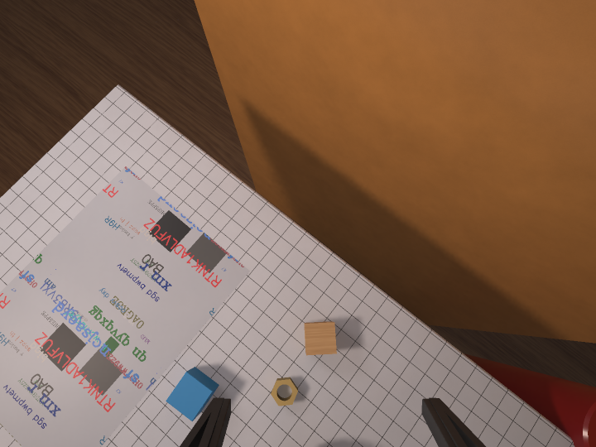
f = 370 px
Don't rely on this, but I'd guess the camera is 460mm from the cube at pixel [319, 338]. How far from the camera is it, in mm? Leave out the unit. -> 391
